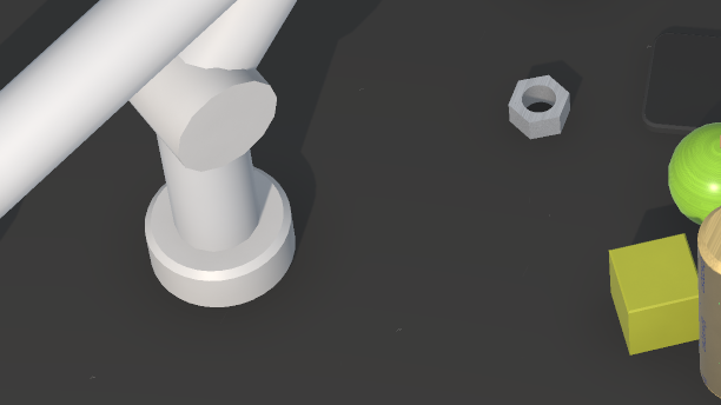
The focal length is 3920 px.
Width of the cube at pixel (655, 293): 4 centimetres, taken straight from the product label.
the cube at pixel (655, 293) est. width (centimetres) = 4
